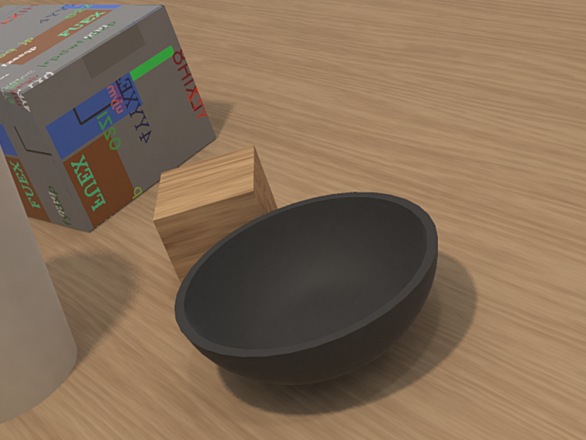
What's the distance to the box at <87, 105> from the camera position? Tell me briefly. Close to 432 millimetres.
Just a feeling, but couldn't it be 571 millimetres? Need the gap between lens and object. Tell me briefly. 432 millimetres, roughly.
